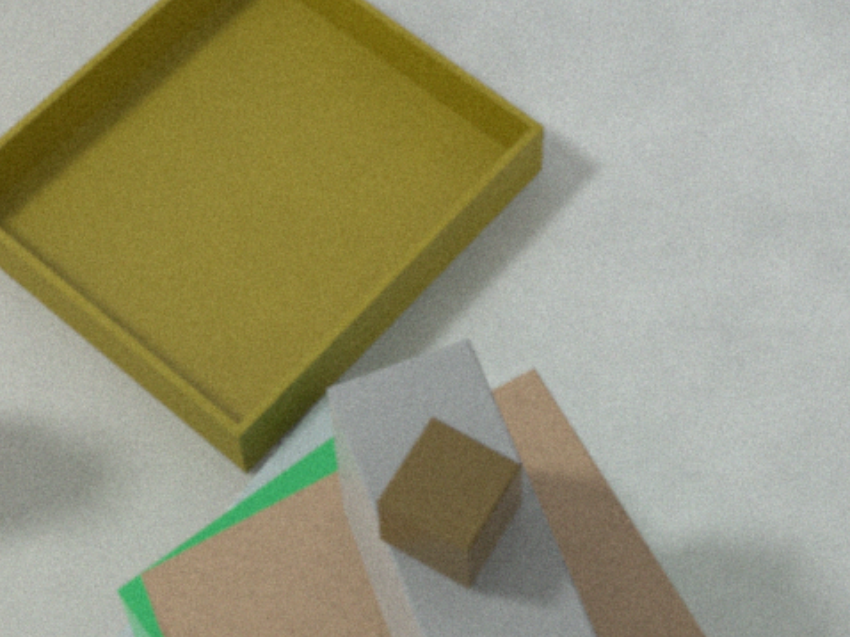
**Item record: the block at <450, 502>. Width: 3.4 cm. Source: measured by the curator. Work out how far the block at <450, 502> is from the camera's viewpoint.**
58.9 cm

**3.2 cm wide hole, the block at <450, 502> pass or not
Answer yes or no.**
no

